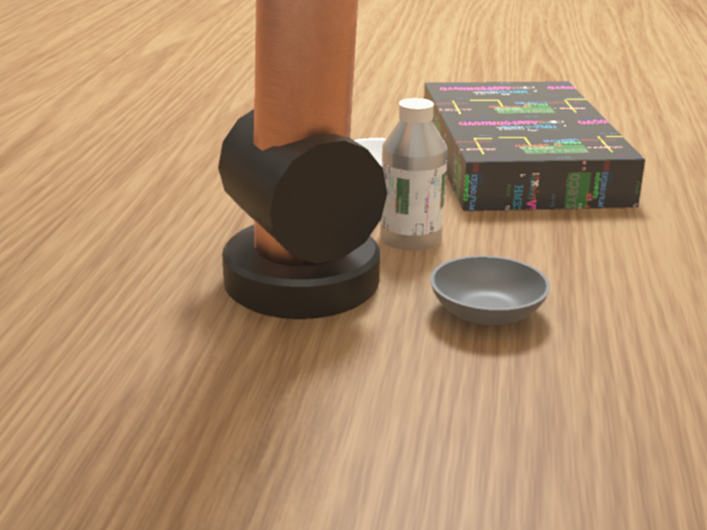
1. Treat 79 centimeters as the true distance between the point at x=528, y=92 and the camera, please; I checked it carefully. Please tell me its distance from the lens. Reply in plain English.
From what you told me, 79 centimeters.
